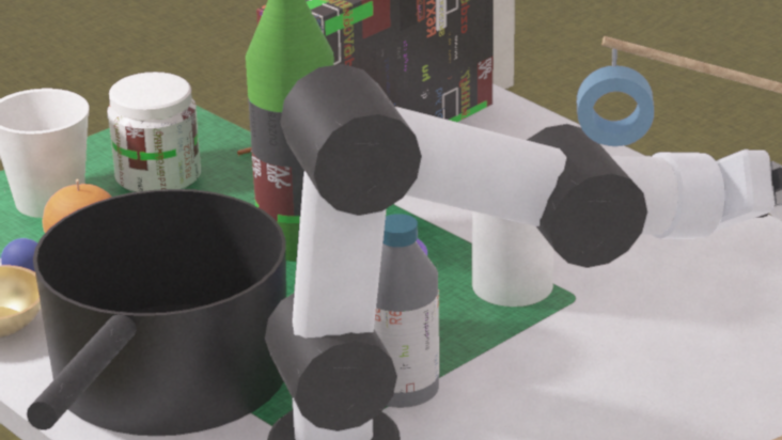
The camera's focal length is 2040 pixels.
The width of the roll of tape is 0.05 m.
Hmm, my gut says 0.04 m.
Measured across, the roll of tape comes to 0.05 m.
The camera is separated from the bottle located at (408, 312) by 1.61 m.
